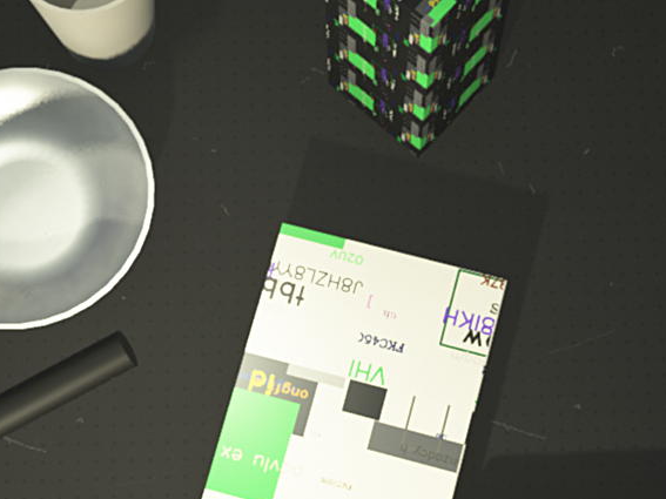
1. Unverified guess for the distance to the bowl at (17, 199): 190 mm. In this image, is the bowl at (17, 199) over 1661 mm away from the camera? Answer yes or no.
No
